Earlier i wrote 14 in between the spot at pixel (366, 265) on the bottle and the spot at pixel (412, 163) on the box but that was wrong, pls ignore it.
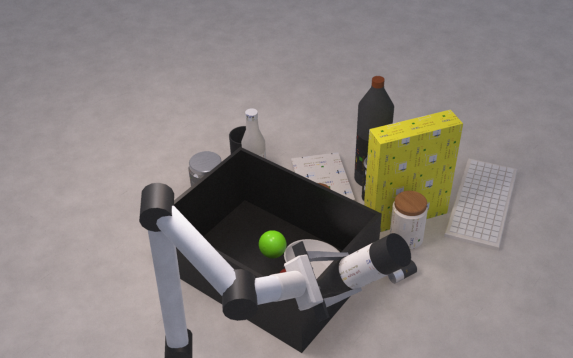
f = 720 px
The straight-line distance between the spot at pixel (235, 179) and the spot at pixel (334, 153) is 13 in.
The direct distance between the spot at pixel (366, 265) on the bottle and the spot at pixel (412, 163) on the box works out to 19 in.
